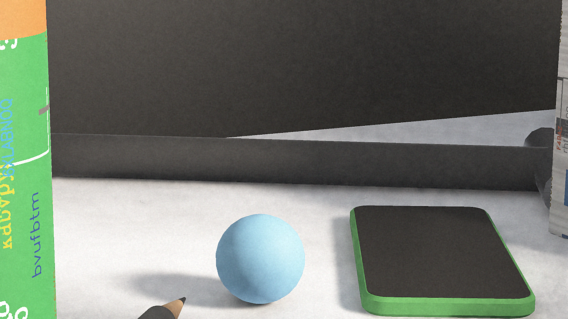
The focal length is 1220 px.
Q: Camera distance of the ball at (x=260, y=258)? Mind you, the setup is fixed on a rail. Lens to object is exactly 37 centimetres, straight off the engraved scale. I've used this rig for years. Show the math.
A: Depth ≈ 37.0 cm (your figure)
No estimate is needed, so the answer is 37.0 cm.
